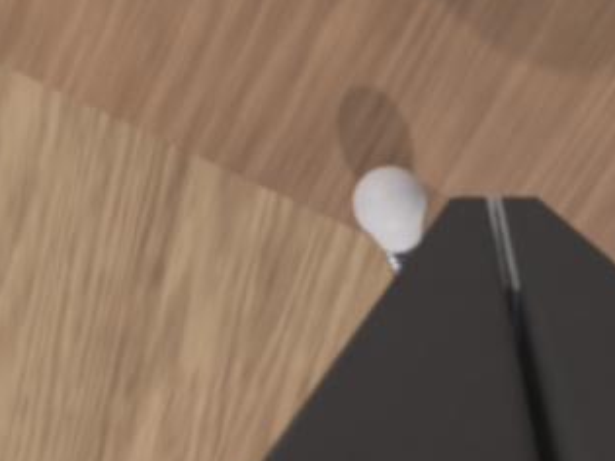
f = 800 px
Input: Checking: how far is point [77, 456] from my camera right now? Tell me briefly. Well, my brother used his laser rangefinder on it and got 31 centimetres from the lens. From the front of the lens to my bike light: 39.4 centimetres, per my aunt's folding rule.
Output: The camera is 31 centimetres from point [77, 456].
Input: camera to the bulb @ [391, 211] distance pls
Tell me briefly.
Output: The camera is 22.7 centimetres from the bulb @ [391, 211].
